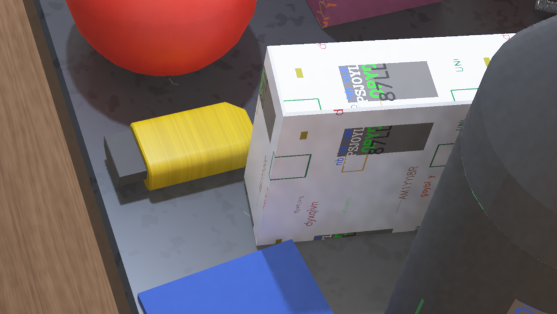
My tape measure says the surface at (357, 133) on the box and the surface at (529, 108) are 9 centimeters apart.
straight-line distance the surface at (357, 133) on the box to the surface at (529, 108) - 9 centimeters.
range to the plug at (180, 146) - 38 centimeters.
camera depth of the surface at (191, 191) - 38 centimeters.
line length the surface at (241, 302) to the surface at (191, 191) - 5 centimeters.
